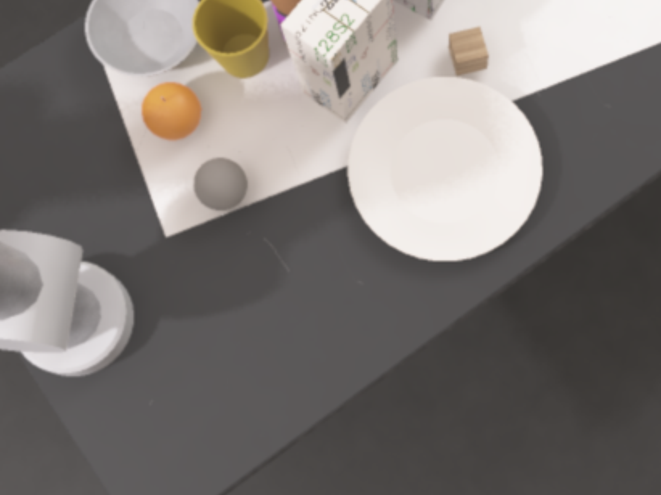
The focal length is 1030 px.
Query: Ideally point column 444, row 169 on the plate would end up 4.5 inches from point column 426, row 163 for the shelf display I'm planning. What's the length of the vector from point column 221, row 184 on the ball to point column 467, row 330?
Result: 29.8 inches
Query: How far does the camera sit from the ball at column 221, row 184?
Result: 42.8 inches
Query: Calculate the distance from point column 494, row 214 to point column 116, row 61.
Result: 17.8 inches
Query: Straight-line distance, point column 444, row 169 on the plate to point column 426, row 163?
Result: 0.8 inches
